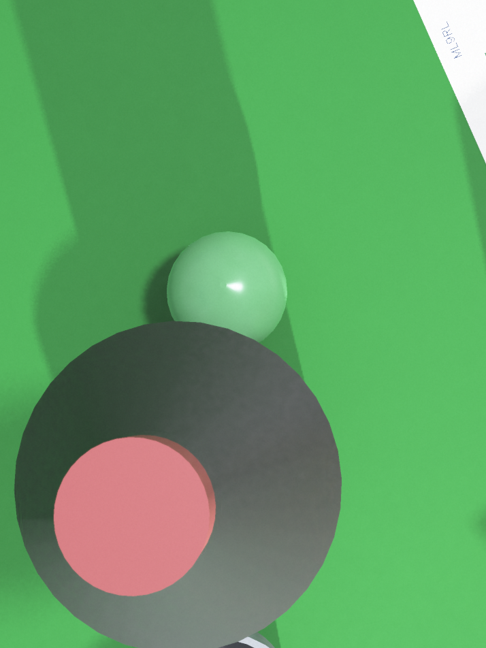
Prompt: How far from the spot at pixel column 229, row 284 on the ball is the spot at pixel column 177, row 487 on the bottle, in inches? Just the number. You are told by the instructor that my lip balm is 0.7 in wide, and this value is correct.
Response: 10.4

